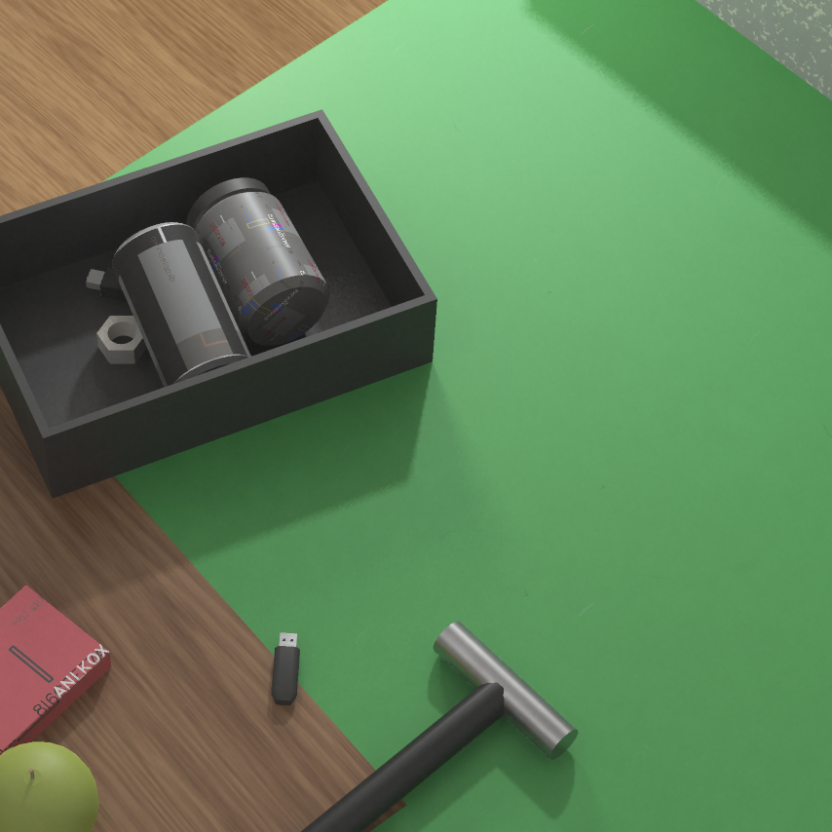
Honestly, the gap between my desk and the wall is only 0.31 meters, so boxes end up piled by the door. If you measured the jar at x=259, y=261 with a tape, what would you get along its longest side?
~0.13 meters
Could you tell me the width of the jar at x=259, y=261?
~0.07 meters
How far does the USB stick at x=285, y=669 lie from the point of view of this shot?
~1.62 meters
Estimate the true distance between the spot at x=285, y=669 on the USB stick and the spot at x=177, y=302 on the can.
~0.28 meters
